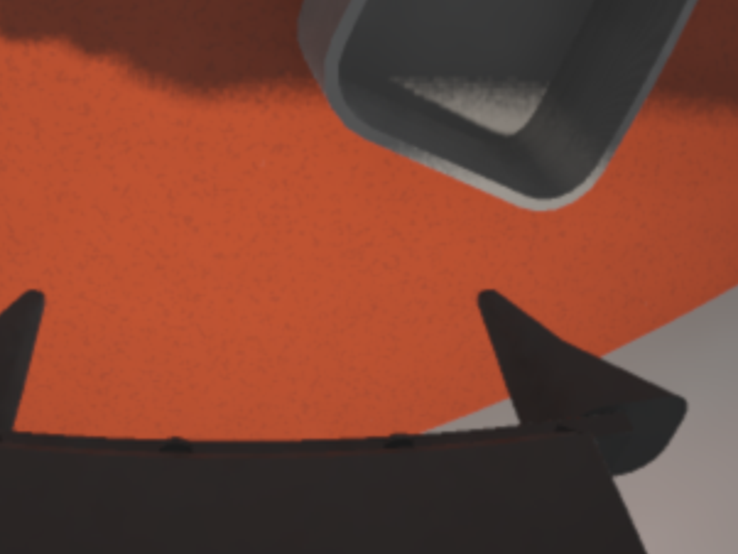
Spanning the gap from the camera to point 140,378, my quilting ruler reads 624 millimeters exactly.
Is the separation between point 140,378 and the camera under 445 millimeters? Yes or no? No.
